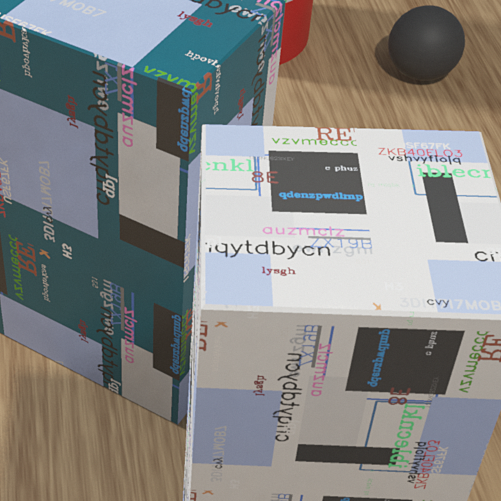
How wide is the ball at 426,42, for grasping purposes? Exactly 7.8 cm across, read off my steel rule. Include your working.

True size ≈ 7.8 cm, as given
Answer: 7.8 cm
